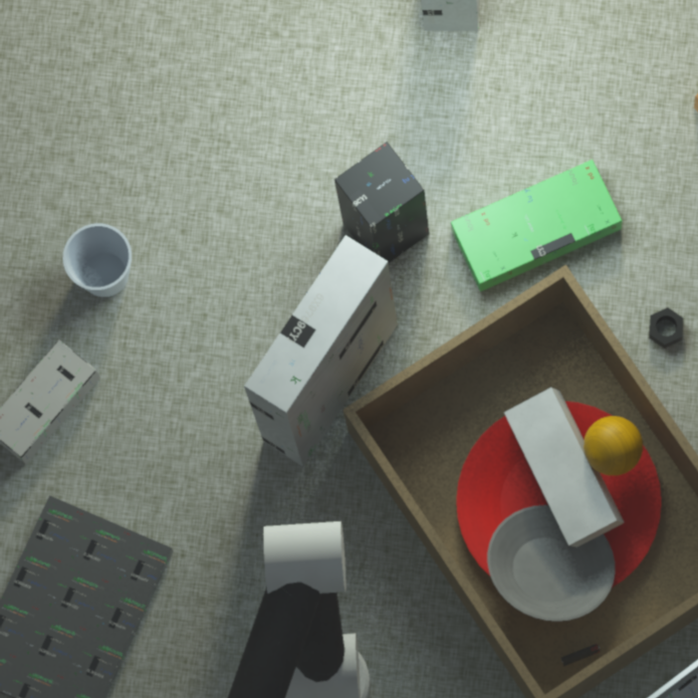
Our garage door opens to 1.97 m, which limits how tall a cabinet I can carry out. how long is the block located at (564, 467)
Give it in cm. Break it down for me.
Depth ≈ 416.1 cm
Edges: (530, 399), (597, 535)
Size in the image = √((597 − 530)² + (535 − 399)²) = 152 px
Focal length ≈ 3700 px
Physical size = depth × size in the image / focal length = 416.1 × 152 / 3700 = 17.1 cm
